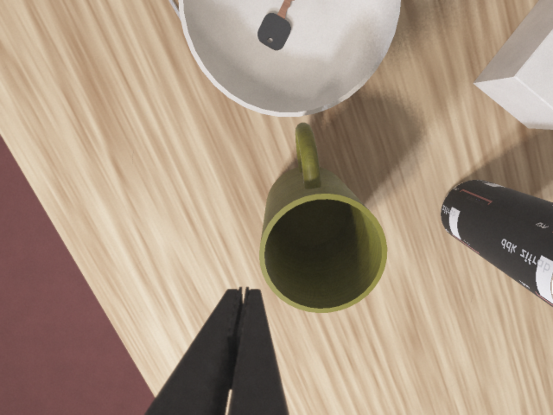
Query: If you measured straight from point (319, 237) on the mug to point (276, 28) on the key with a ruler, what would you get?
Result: Approximately 167mm.
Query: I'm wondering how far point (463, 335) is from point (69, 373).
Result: ~1210mm
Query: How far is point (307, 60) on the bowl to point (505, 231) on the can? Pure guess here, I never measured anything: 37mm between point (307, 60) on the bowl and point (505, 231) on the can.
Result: ~179mm
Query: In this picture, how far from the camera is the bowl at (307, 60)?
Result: Depth: 267mm.
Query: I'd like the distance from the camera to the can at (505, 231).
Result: 214mm from the camera.
